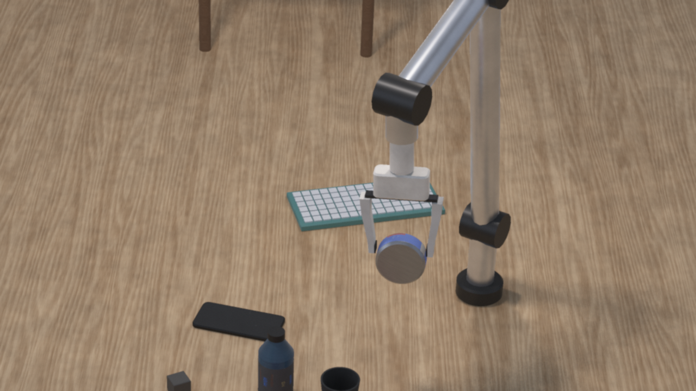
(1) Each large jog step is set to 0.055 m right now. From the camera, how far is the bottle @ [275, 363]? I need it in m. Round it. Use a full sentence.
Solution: The depth at the bottle @ [275, 363] is 3 m.
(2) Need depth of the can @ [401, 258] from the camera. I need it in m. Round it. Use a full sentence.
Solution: The z-distance from the camera to the can @ [401, 258] is 3 m.
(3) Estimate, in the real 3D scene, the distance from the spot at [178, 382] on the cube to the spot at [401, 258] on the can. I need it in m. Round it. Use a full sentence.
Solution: The segment joining the spot at [178, 382] on the cube and the spot at [401, 258] on the can has a length of 0.5 m.
